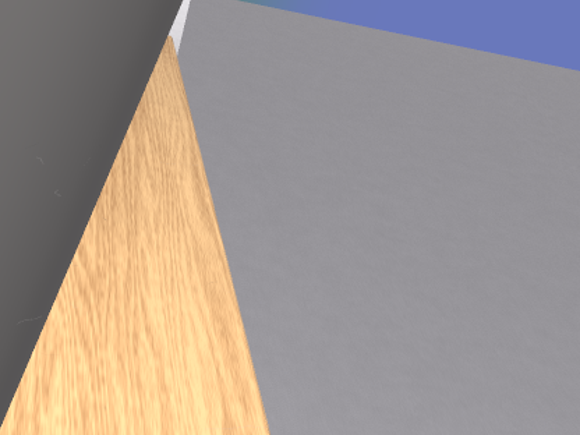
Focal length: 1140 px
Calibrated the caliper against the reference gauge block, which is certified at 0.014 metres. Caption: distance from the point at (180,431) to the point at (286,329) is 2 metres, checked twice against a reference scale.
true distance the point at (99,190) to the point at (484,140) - 4.18 metres
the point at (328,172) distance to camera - 3.66 metres
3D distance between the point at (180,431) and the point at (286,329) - 2 metres
